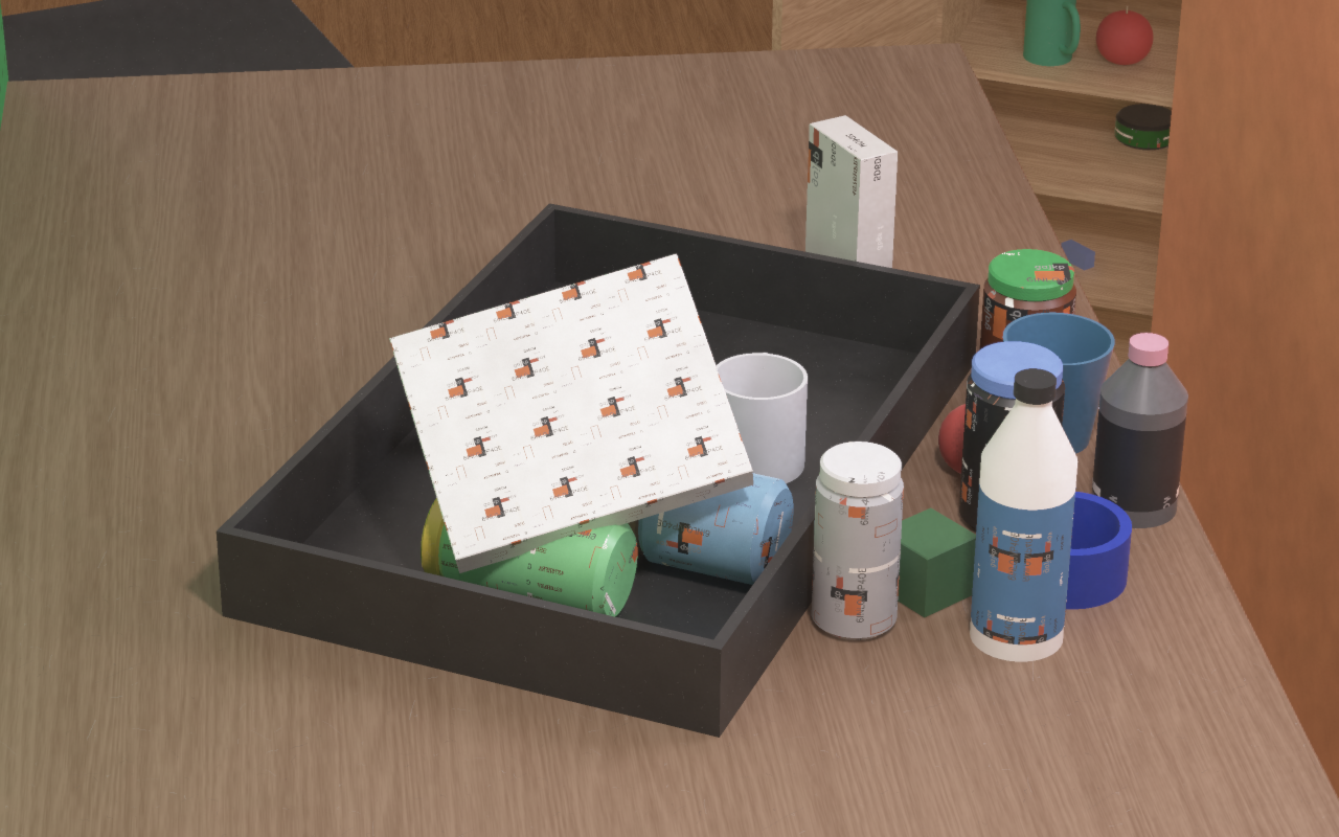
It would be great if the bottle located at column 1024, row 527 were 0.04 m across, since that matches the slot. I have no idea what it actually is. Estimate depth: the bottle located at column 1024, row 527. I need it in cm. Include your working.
Actual size ~ 6.7 cm
Endpoints: (978, 511), (1072, 518)
Apparent size = sqrt((1072 - 978)**2 + (518 - 511)**2) = 94 px
Focal length ~ 3190 px
Distance = focal length * actual size / apparent size = 3190 * 6.7 / 94 = 227.4 cm
